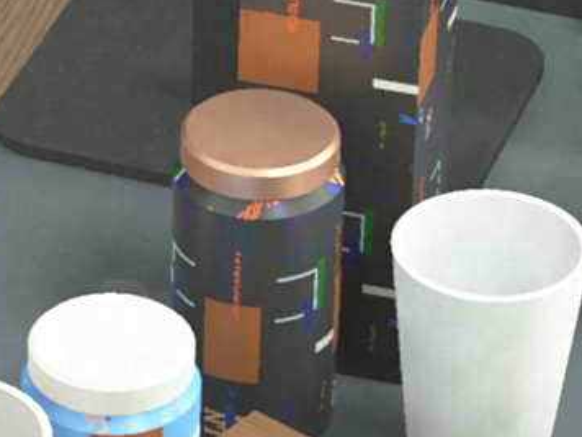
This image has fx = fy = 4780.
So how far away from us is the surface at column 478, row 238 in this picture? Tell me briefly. It's about 191 centimeters away.
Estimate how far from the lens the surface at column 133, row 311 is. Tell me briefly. Close to 181 centimeters.
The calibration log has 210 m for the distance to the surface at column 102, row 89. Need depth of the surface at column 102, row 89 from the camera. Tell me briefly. Roughly 214 centimeters. The 210 m figure must have the wrong number or unit.
